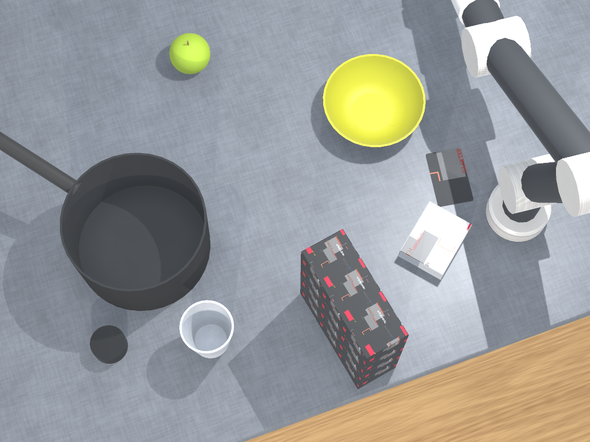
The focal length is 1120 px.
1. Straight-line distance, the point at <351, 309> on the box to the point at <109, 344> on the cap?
Roughly 0.37 m
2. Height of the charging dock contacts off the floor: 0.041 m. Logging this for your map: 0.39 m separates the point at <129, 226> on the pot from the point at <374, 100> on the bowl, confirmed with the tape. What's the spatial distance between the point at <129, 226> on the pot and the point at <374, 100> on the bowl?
0.39 m
